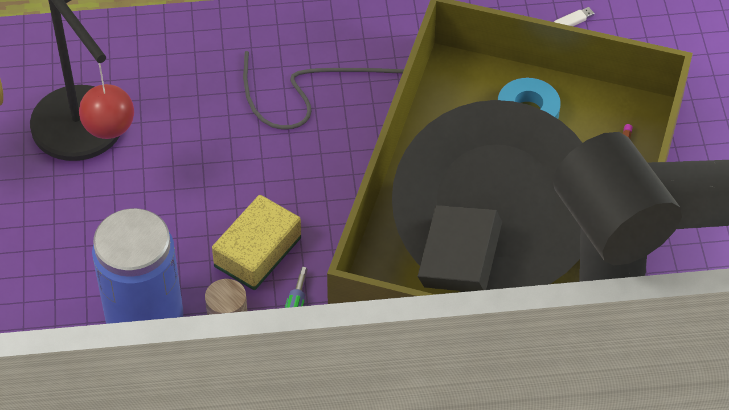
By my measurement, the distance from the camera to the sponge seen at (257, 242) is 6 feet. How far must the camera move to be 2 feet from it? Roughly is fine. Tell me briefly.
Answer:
That would be 4 feet.
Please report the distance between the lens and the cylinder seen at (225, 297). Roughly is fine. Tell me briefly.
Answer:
It's 6 feet away.
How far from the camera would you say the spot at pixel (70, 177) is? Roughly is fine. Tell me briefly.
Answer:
The camera is 6 feet from the spot at pixel (70, 177).
